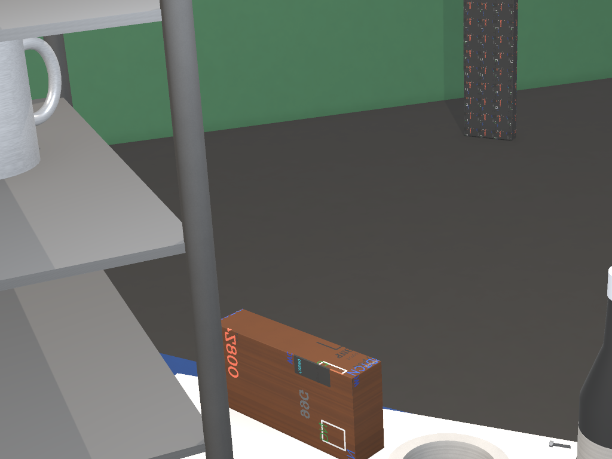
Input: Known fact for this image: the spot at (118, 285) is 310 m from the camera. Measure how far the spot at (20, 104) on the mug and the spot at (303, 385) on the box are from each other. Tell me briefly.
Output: About 0.337 m, straight-line.
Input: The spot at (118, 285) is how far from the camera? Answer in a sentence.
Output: That 310 m doesn't fit this picture. I'd estimate 2.924 m.
